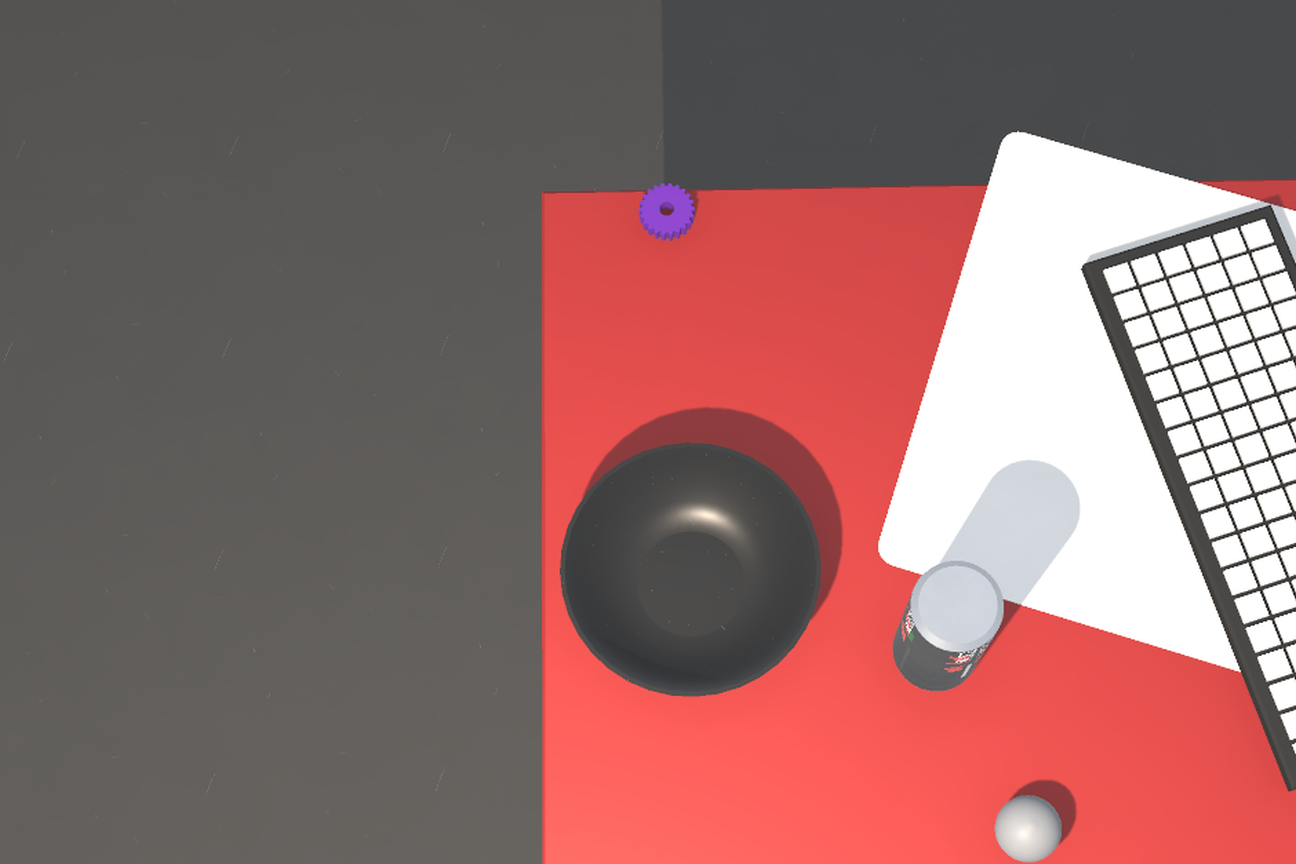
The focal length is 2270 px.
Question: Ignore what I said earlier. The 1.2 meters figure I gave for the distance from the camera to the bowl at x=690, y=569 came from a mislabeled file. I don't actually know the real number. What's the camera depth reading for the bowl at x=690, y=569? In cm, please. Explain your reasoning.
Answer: Actual size ~ 15.8 cm
Edge pixels: (600, 660), (781, 479)
Size in pixels = sqrt((781 - 600)**2 + (660 - 479)**2) = 256 px
Depth = focal length * actual size / size in pixels = 2270 * 15.8 / 256 = 140.1 cm
